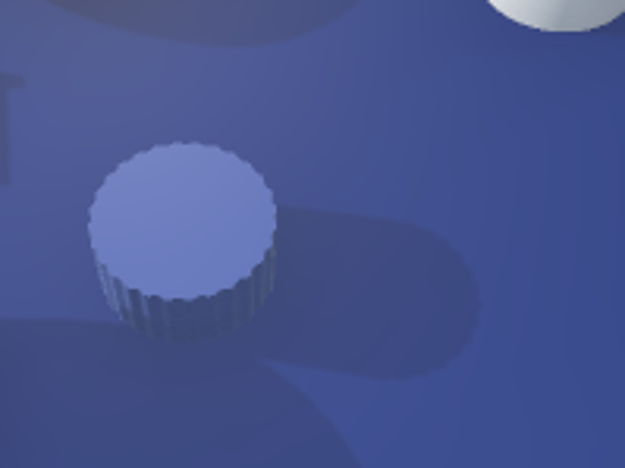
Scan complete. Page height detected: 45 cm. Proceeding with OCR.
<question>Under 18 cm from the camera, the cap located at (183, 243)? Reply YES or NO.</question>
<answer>NO.</answer>
